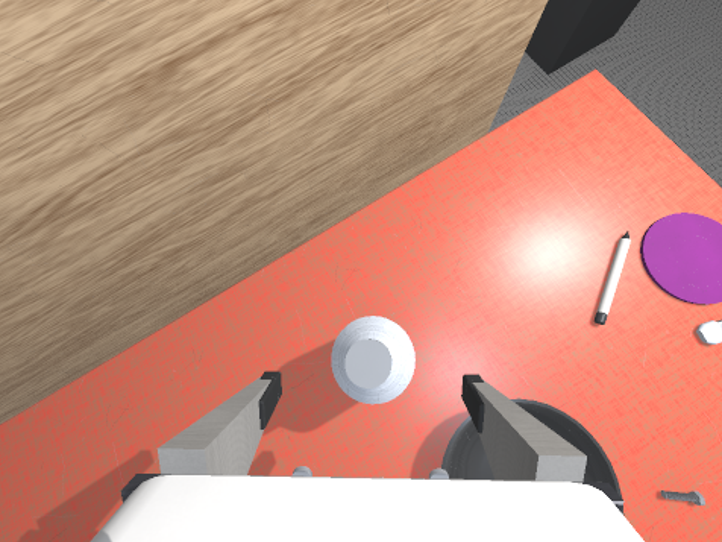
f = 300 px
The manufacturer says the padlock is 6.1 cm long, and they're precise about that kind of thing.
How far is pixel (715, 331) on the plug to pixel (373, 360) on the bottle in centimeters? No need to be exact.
35 cm.
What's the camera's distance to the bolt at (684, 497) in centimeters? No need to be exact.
25 cm.
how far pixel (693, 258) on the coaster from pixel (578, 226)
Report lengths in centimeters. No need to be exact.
11 cm.
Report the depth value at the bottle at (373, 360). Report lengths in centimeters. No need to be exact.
19 cm.
